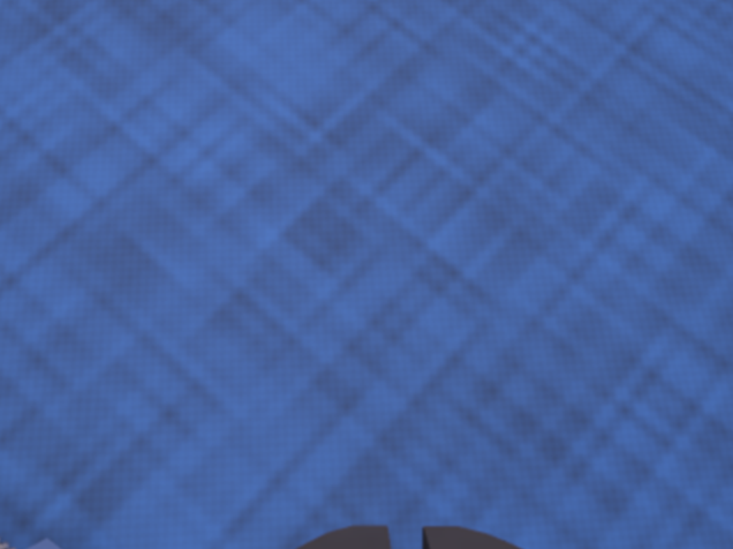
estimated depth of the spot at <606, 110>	23.6 cm
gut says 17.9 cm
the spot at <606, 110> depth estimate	23.6 cm
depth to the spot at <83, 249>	21.1 cm
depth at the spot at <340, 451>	19.5 cm
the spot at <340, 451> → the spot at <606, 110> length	11.6 cm
